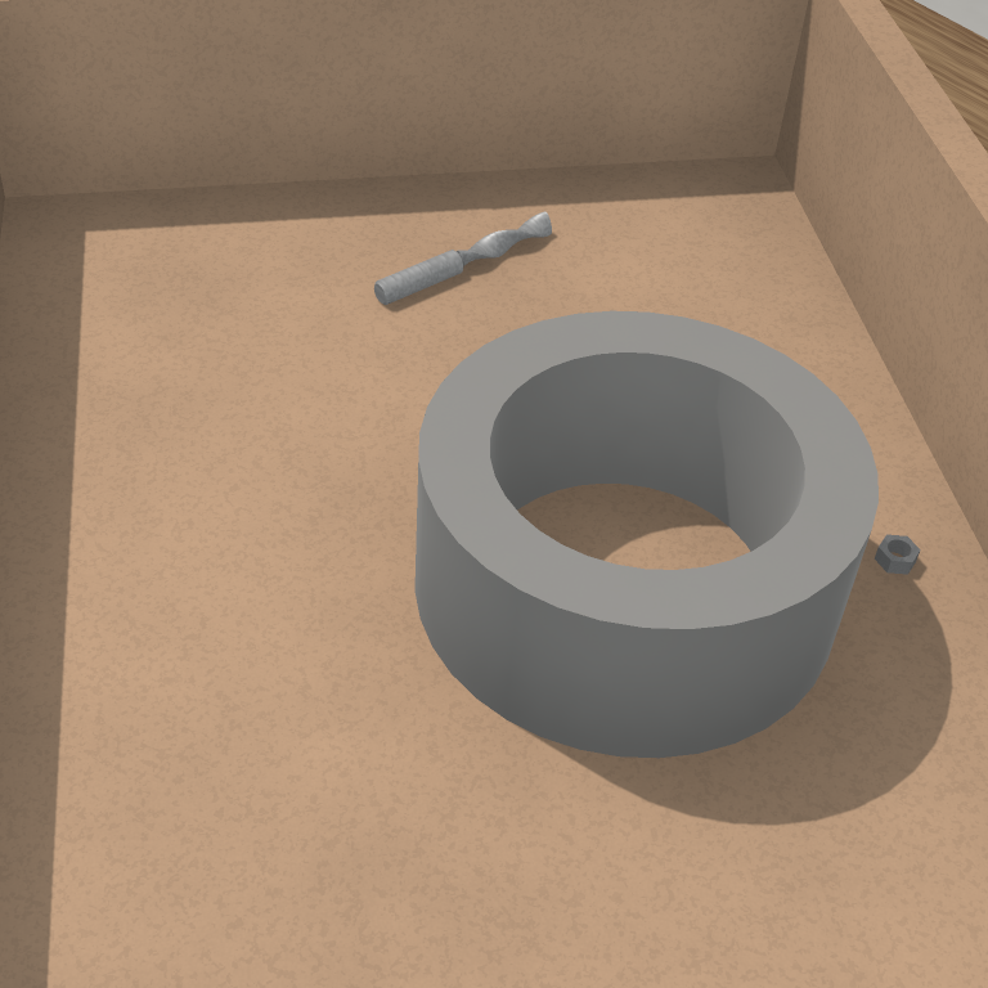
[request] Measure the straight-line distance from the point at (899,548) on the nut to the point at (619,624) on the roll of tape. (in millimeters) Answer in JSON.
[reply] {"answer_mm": 119}
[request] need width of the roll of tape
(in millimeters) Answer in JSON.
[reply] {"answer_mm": 104}
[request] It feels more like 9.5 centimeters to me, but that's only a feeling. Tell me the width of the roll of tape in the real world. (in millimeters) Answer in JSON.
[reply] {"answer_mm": 104}
